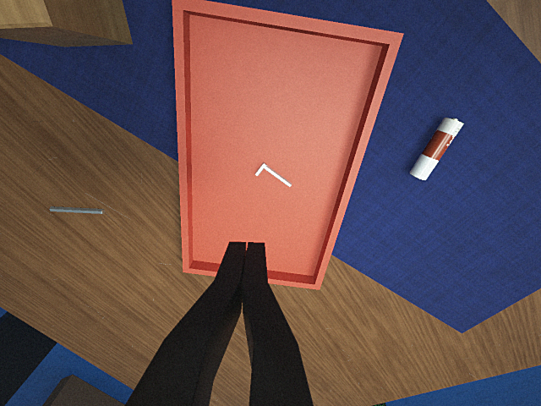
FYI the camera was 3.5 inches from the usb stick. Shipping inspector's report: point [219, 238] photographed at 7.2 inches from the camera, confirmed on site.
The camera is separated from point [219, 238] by 7.2 inches.
